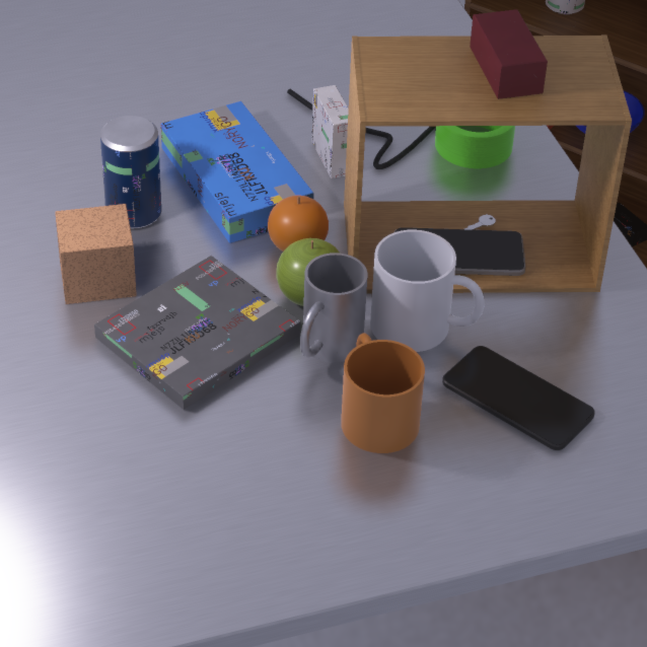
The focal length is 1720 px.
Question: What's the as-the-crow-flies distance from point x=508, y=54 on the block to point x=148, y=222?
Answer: roughly 48 centimeters

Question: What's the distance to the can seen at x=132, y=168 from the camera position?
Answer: roughly 194 centimeters

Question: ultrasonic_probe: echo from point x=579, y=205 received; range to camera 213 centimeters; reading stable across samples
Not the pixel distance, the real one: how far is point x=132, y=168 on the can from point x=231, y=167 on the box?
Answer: roughly 15 centimeters

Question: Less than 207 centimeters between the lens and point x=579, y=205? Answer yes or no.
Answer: no

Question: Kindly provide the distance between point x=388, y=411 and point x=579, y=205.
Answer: roughly 47 centimeters

